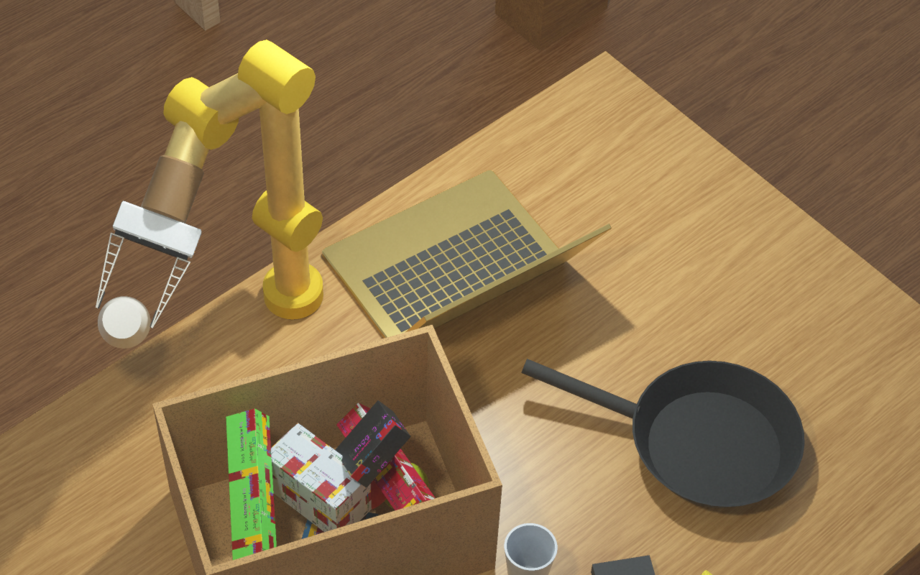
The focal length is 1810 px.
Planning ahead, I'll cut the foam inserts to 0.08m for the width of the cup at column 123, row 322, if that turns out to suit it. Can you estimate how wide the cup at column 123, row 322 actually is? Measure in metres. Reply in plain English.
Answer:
The cup at column 123, row 322 measures 0.07m across.
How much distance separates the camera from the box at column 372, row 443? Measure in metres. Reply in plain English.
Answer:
The camera sees the box at column 372, row 443 at a depth of 2.29m.
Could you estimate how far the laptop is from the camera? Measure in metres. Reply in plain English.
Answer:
The scene depth at the laptop is 2.73m.
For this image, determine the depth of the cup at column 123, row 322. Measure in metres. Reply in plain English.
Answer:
The z-distance from the camera to the cup at column 123, row 322 is 2.3m.
